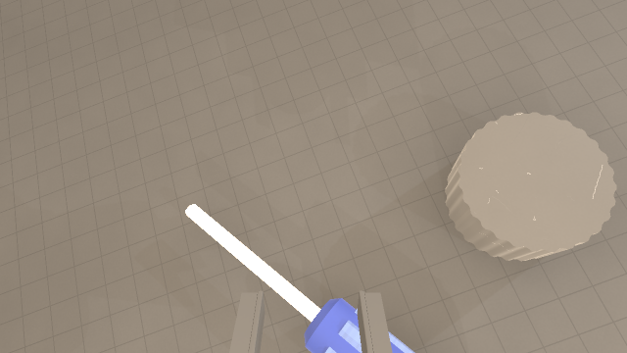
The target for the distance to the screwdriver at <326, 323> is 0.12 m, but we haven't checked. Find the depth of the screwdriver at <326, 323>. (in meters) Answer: 0.137 m
